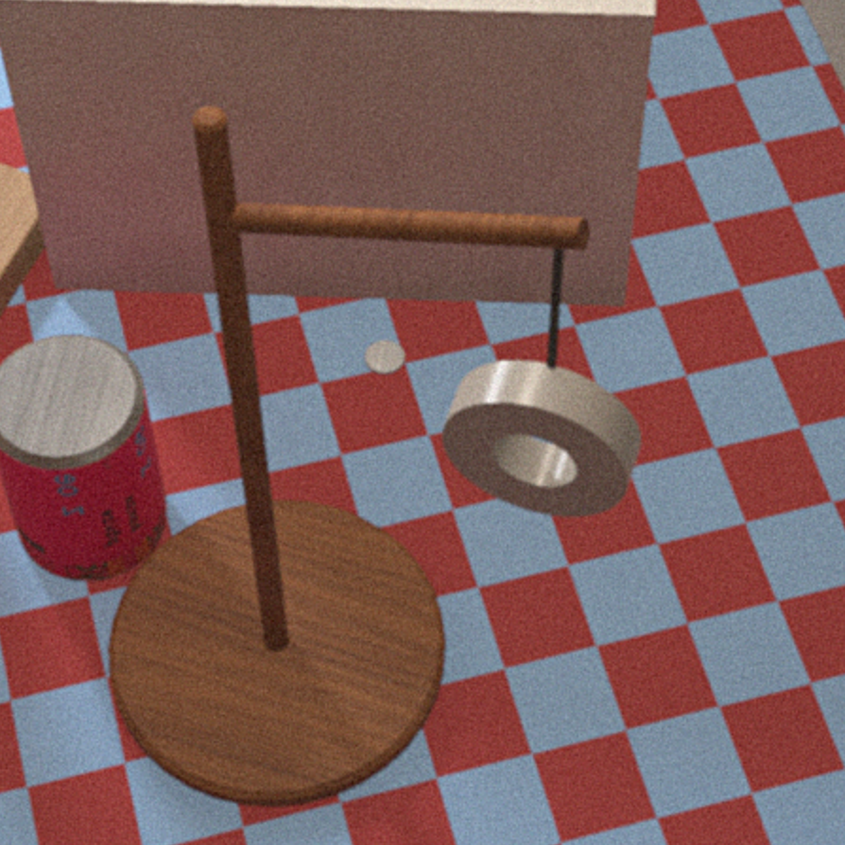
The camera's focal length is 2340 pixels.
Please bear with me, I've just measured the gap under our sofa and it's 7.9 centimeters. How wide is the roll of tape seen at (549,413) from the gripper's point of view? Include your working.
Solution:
Depth ≈ 84.8 cm
Endpoints: (451, 408), (632, 469)
Apparent size = √((632 − 451)² + (469 − 408)²) = 191 px
Real size = depth × apparent size / focal length = 84.8 × 191 / 2340 = 6.9 cm
